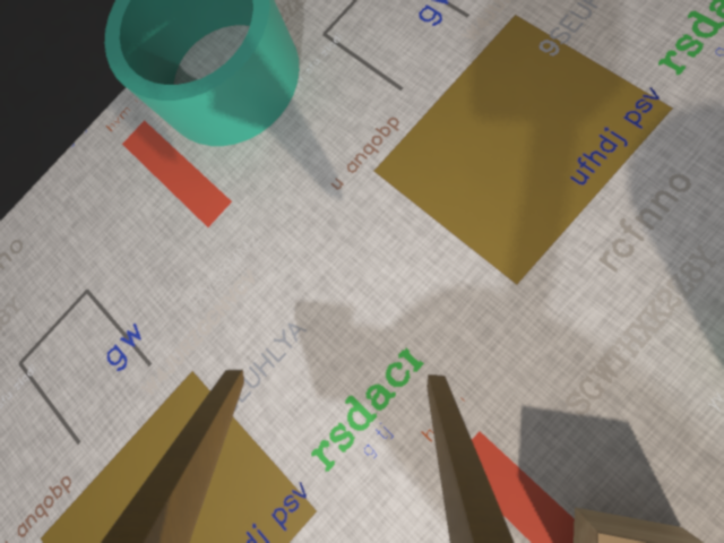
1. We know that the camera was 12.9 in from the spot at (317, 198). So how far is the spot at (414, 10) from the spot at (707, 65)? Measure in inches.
8.5 in
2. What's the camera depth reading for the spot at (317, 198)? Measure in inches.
12.9 in
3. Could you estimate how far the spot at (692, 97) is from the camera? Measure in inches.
11.6 in
